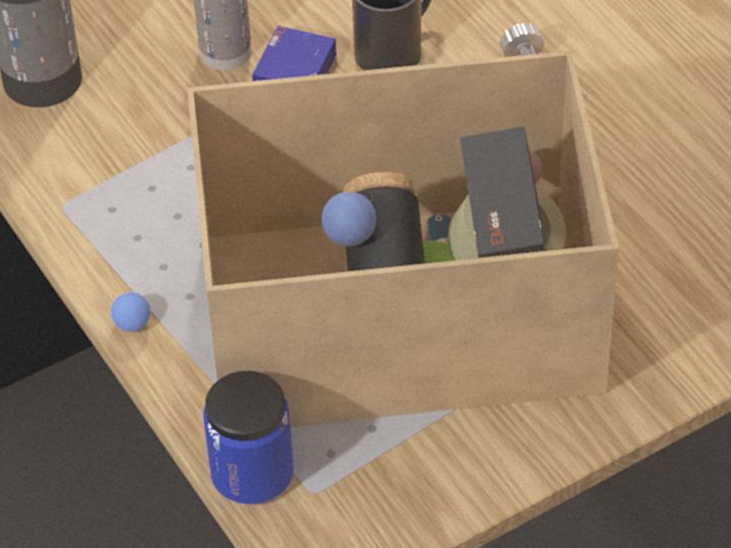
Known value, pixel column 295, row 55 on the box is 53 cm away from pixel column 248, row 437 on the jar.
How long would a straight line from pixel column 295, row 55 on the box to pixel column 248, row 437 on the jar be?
A string stretched from pixel column 295, row 55 on the box to pixel column 248, row 437 on the jar would measure 53 cm.
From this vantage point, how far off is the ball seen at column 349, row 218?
The distance between the lens and the ball seen at column 349, row 218 is 205 cm.
